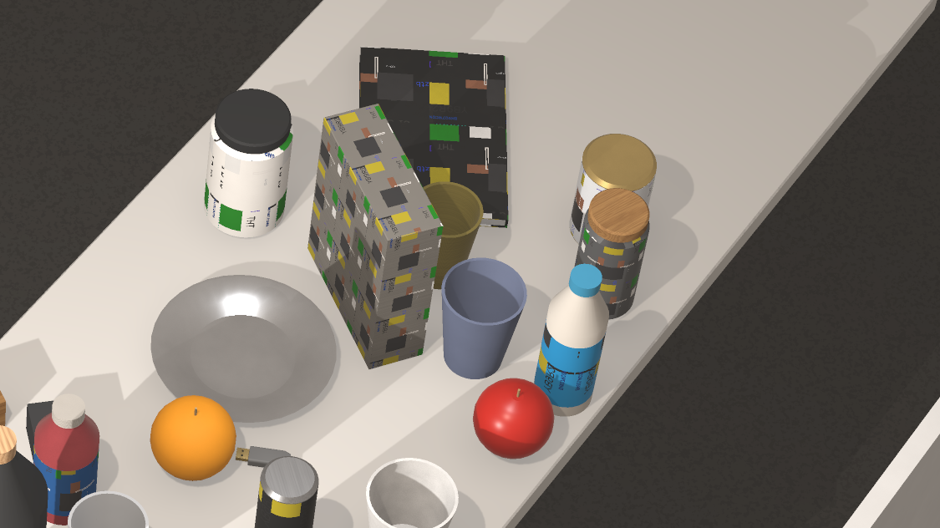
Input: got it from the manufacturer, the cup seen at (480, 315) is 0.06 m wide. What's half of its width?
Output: Going by the figure you gave, it's 0.03 m.
